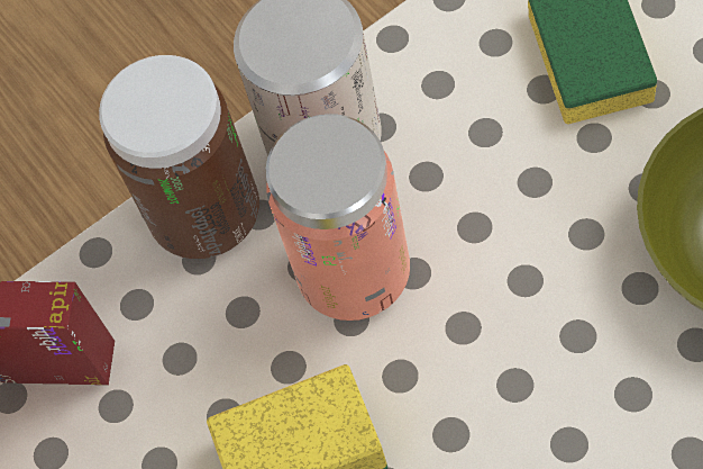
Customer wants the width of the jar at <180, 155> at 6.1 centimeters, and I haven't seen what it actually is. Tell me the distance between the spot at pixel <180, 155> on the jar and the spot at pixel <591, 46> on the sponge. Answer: 27.3 centimeters
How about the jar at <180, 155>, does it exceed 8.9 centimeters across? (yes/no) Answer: no
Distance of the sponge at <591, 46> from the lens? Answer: 87.5 centimeters
